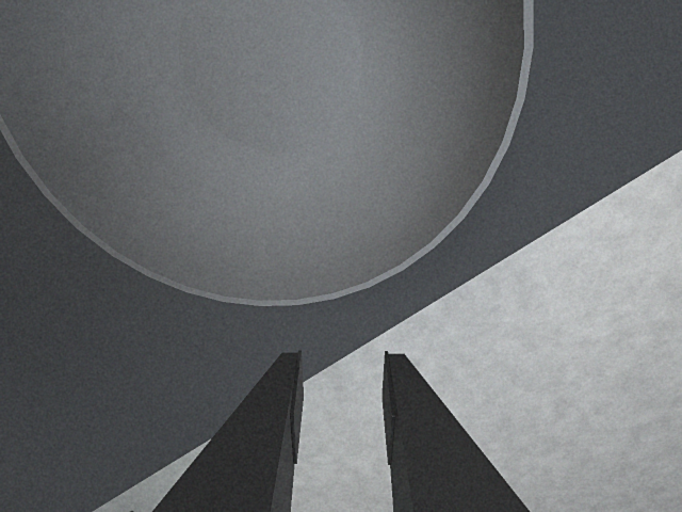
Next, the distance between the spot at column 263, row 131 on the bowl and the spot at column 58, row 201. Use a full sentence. Measured in 3D, the distance from the spot at column 263, row 131 on the bowl to the spot at column 58, row 201 is 8.9 cm.
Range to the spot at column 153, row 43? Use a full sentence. The depth of the spot at column 153, row 43 is 19.5 cm.
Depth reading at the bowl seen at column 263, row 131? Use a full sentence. The camera is separated from the bowl seen at column 263, row 131 by 21.5 cm.
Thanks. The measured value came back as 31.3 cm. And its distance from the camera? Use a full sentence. Relative to the camera, the bowl seen at column 263, row 131 sits at a depth of 31.3 cm.
